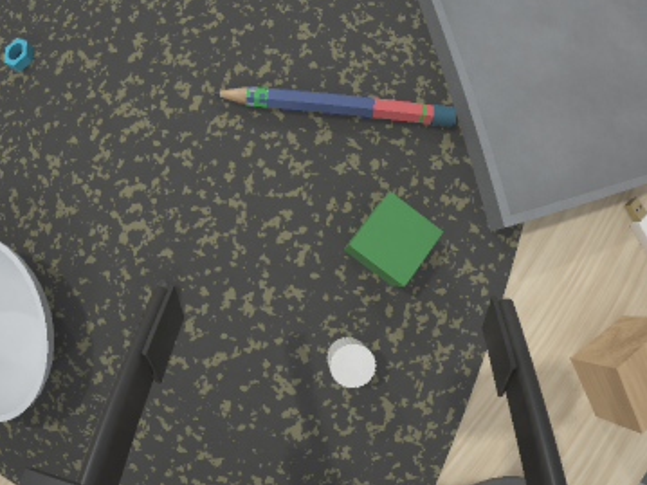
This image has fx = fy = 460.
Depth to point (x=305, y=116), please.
22 centimetres.

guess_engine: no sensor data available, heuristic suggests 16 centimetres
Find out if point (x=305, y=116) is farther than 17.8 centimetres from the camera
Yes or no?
Yes.

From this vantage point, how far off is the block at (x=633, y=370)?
17.7 centimetres.

